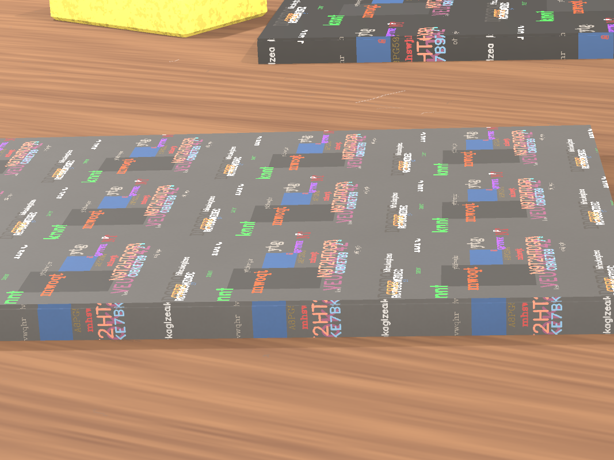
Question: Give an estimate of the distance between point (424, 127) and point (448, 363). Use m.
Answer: 0.217 metres

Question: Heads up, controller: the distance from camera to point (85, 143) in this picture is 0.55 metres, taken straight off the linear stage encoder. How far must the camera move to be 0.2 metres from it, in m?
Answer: 0.35 metres

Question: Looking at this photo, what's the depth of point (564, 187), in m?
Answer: 0.483 metres

